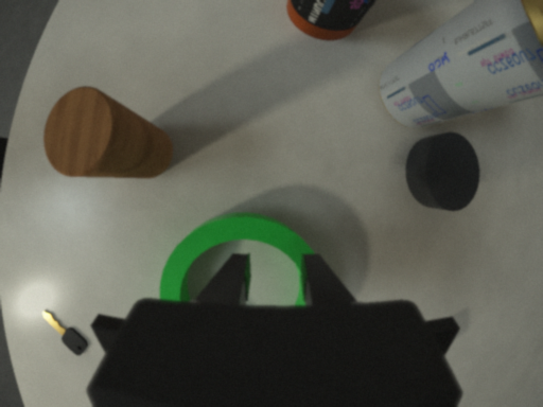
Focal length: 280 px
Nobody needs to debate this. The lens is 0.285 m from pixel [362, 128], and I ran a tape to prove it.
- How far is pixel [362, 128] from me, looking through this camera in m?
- 0.285 m
